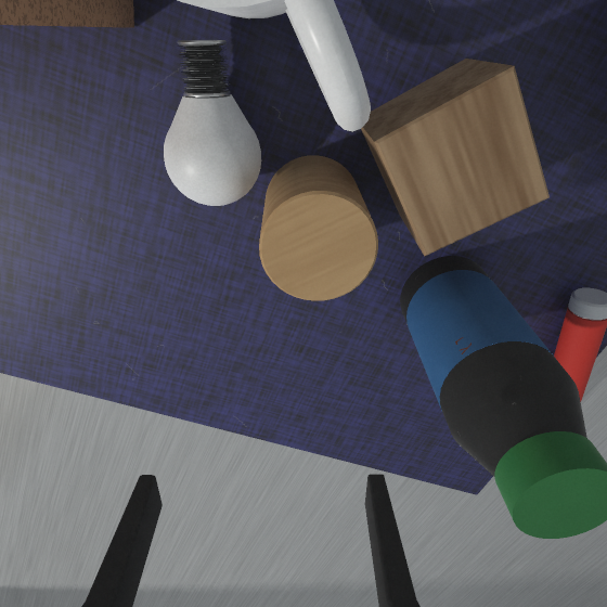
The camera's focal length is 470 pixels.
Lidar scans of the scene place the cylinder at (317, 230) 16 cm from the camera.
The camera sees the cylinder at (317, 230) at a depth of 16 cm.
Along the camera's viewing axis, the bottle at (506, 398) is 15 cm out.
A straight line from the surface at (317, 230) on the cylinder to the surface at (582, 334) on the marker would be 15 cm long.
